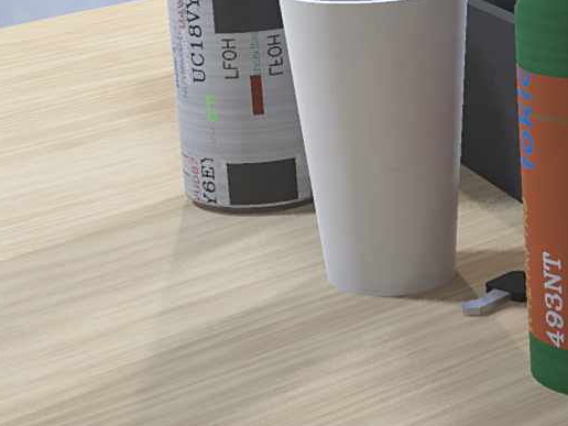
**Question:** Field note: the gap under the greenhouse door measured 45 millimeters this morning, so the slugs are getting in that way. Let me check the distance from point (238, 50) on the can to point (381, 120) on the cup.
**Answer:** 126 millimeters

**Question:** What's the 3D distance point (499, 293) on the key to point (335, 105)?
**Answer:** 88 millimeters

